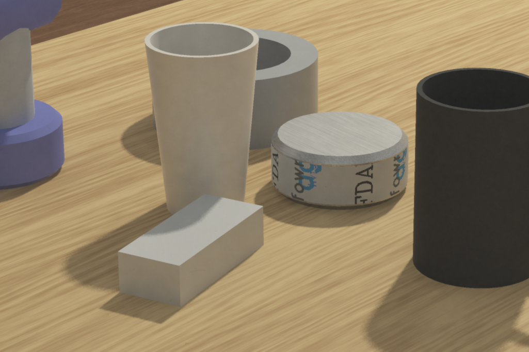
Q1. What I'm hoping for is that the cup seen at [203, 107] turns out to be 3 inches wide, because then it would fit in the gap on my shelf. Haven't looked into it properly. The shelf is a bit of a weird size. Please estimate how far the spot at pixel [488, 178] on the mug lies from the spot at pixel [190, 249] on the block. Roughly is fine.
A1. 7 inches

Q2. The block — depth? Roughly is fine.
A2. 39 inches

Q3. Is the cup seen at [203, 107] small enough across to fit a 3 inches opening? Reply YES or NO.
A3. YES

